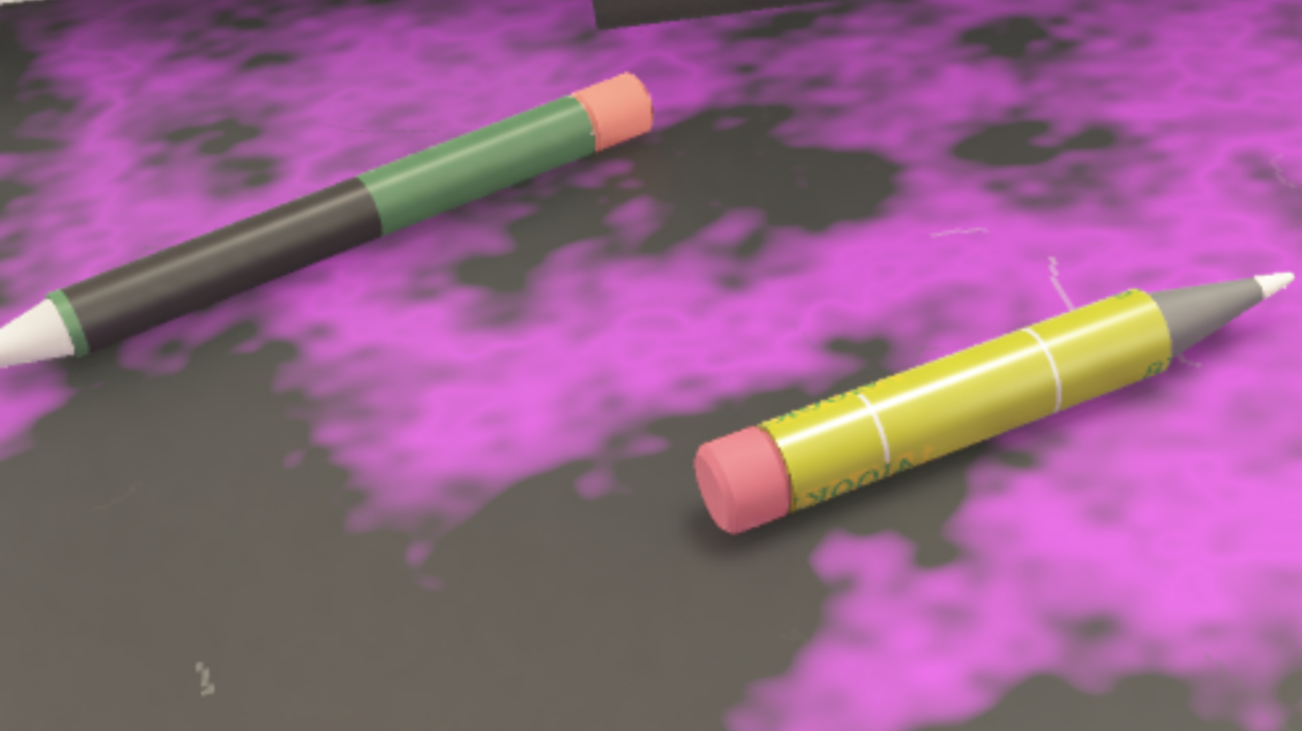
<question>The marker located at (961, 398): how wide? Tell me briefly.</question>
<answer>Close to 1.1 centimeters.</answer>
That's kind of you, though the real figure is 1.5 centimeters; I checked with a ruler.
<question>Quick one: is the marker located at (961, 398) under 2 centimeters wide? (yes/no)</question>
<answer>Yes.</answer>
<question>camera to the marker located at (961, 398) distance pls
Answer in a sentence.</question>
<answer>That's 34.8 centimeters.</answer>
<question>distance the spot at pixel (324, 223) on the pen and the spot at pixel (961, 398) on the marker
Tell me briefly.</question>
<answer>15.3 centimeters</answer>
